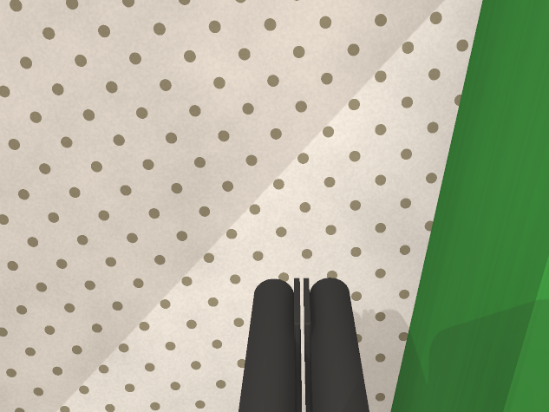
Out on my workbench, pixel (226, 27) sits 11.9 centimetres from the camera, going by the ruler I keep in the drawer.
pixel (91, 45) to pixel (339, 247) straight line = 6.6 centimetres.
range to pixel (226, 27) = 11.9 centimetres.
